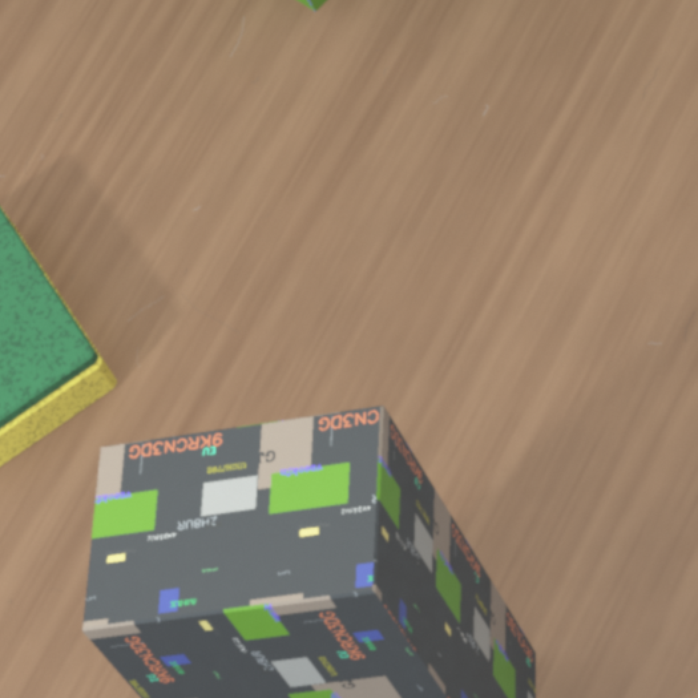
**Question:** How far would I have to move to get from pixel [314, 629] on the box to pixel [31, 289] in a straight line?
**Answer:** approximately 321 mm

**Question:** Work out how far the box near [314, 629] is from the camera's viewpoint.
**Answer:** approximately 892 mm

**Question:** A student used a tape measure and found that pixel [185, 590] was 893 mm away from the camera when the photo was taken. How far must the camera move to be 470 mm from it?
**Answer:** 423 mm

